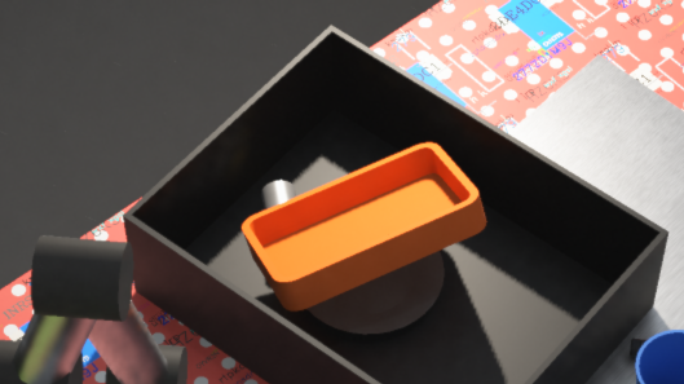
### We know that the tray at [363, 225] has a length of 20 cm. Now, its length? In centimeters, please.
20cm

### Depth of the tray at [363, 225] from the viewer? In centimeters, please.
182cm

